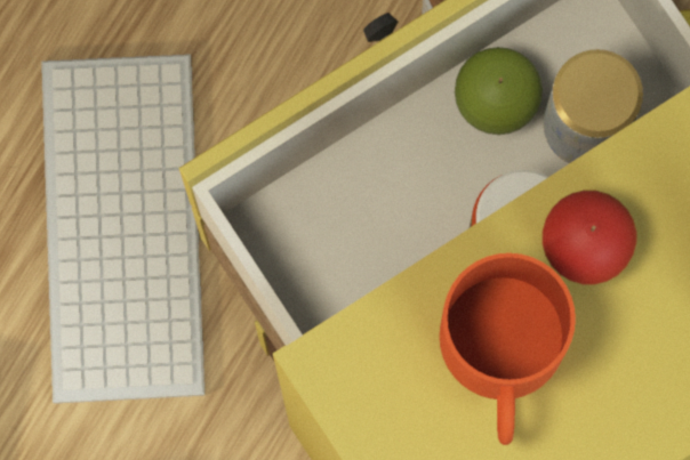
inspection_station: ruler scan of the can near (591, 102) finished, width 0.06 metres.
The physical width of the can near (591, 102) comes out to 0.06 metres.
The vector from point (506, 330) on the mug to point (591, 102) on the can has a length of 0.18 metres.
